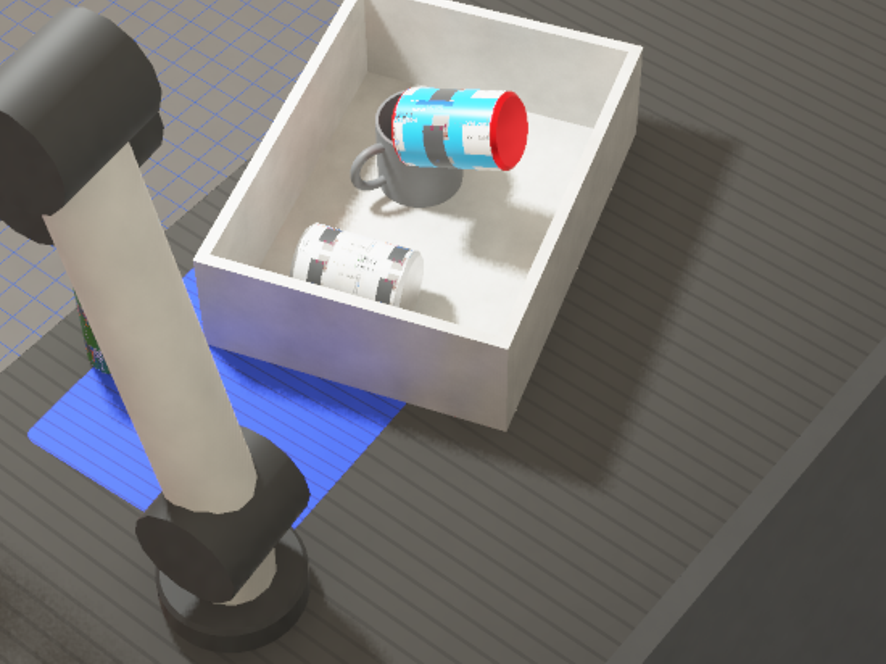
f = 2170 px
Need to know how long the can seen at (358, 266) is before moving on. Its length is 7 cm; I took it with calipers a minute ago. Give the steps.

Real size ≈ 7.0 cm, as given
Answer: 7.0 cm
